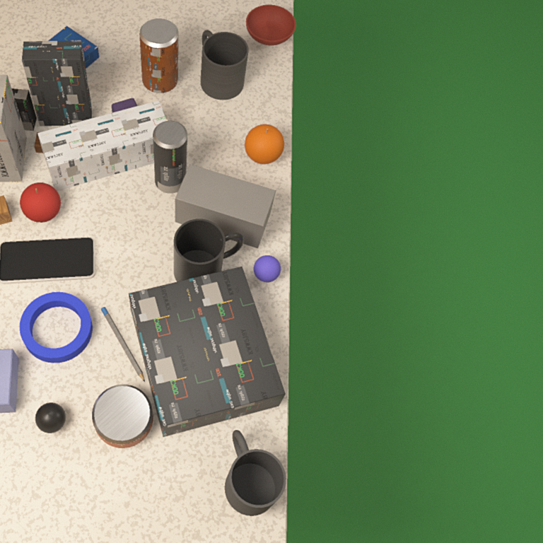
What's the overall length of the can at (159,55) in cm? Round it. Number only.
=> 13
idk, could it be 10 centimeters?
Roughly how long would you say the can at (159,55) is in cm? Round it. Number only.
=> 13
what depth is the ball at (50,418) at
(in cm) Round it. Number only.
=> 95
